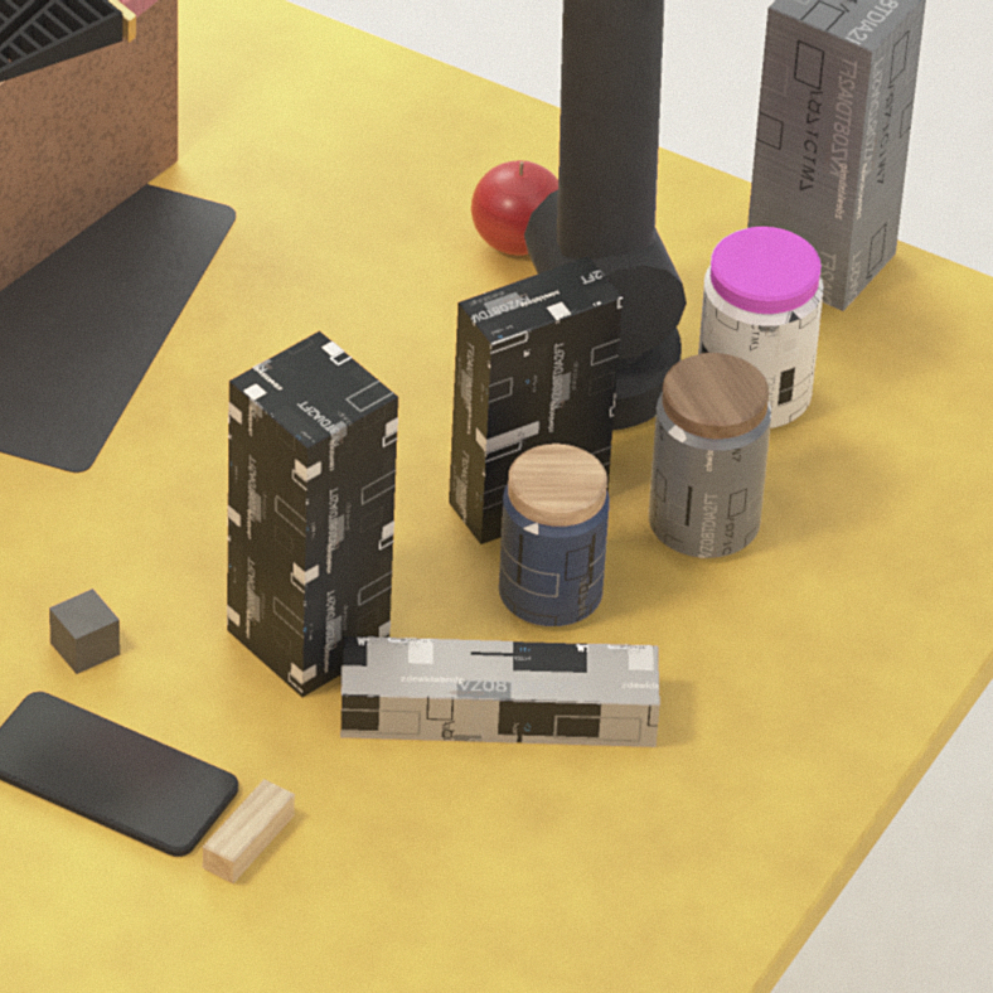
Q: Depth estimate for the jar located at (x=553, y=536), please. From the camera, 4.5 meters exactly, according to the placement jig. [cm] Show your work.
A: Distance ≈ 450.0 cm (your figure)
Answer: 450.0 cm
